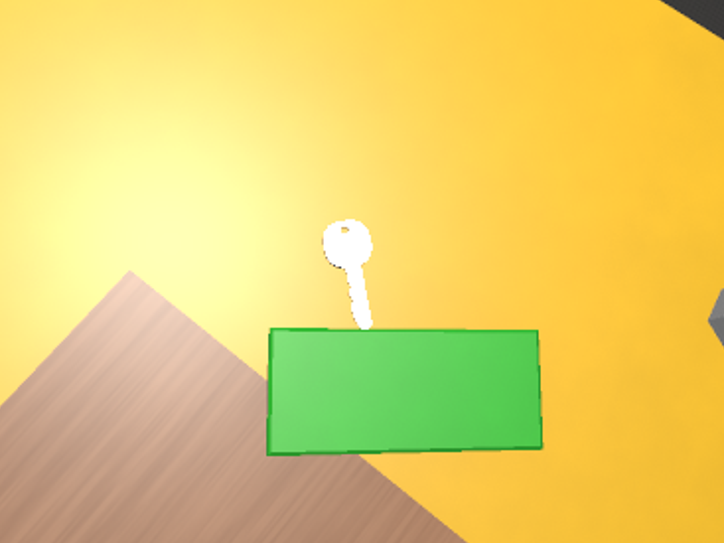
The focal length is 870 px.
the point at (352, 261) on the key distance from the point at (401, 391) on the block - 0.074 m
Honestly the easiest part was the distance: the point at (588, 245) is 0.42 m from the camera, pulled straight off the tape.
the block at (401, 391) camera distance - 0.354 m
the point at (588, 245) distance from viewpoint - 0.42 m
